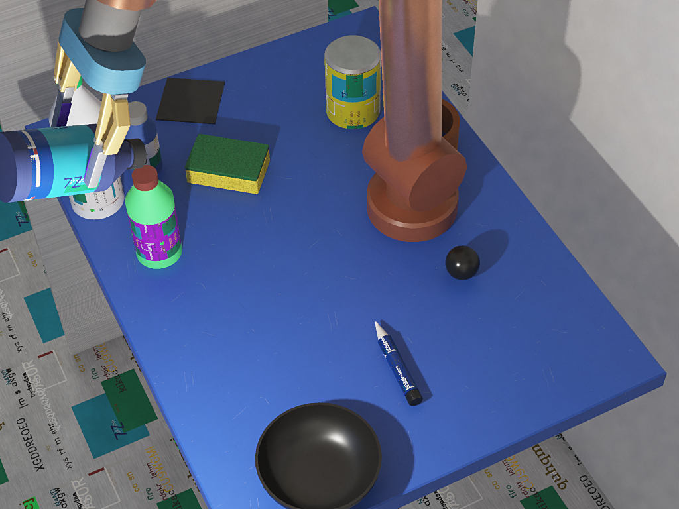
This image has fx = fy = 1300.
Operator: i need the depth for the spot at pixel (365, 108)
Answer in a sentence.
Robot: In camera coordinates, the spot at pixel (365, 108) has a depth of 1734 millimeters.
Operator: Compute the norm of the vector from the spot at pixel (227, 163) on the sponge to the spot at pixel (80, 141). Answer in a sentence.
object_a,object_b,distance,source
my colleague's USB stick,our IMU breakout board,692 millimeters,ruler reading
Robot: A string stretched from the spot at pixel (227, 163) on the sponge to the spot at pixel (80, 141) would measure 475 millimeters.
